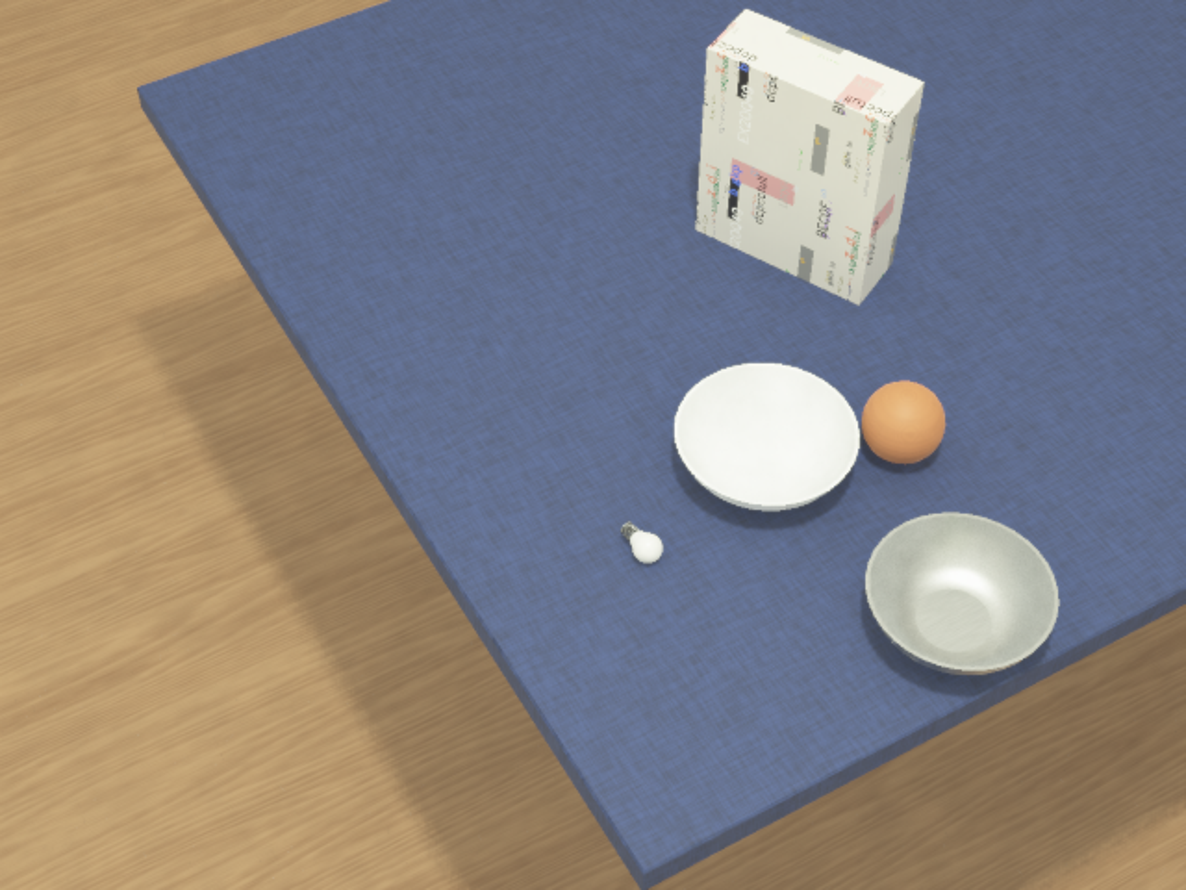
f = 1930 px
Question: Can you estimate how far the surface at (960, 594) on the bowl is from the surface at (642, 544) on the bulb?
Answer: Approximately 0.25 m

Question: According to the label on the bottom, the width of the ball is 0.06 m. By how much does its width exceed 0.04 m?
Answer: 0.02 m

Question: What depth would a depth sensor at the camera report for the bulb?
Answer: Approximately 1.4 m

